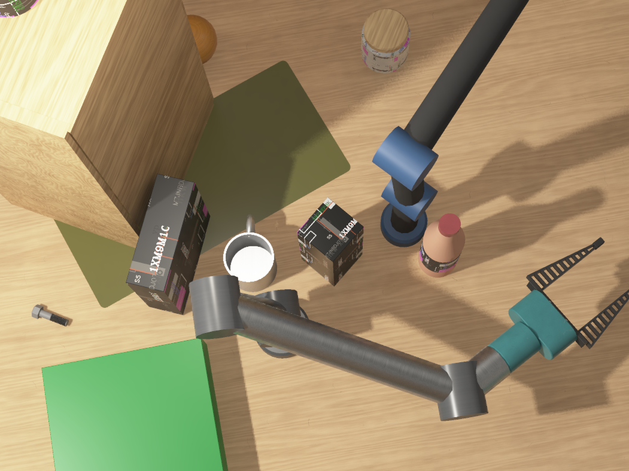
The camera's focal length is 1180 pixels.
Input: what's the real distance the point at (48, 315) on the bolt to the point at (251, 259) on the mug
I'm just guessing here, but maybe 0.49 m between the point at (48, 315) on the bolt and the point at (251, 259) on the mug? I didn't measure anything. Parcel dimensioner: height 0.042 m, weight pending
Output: My estimate is 0.33 m.
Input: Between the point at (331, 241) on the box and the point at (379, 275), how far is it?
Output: Approximately 0.2 m.
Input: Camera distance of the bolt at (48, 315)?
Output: 1.83 m from the camera.
